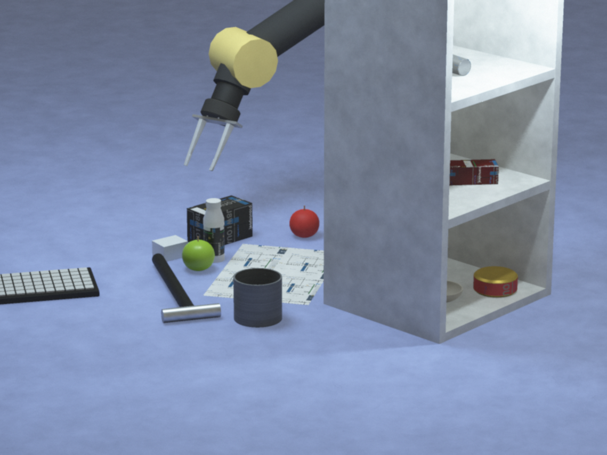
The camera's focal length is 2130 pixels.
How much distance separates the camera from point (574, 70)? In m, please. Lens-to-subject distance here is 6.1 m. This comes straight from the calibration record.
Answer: 6.1 m.
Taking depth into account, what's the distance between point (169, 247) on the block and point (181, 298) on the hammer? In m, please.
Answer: 0.3 m
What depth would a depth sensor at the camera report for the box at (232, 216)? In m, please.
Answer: It's 4.7 m away.
